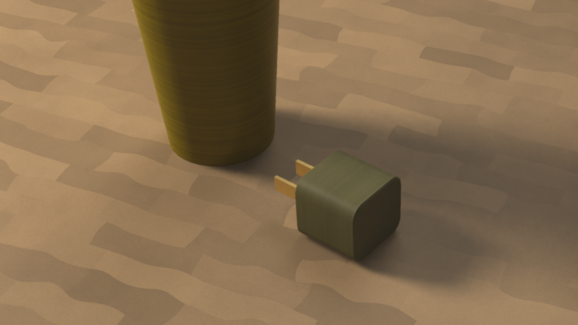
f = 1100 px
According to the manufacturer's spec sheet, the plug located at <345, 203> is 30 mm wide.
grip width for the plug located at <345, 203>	30 mm
